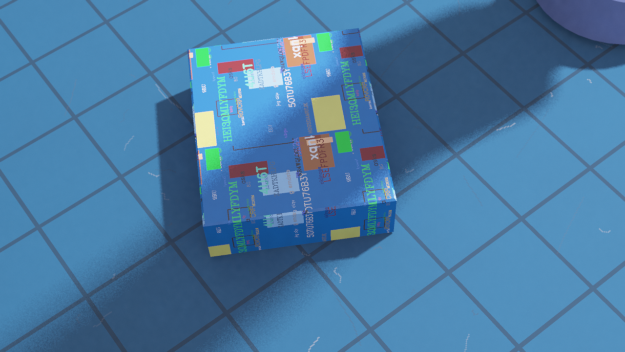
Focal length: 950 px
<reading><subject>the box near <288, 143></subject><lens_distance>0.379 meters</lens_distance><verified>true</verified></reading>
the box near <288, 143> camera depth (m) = 0.379
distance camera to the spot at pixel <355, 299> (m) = 0.371
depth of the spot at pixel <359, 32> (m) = 0.41
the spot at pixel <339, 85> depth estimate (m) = 0.394
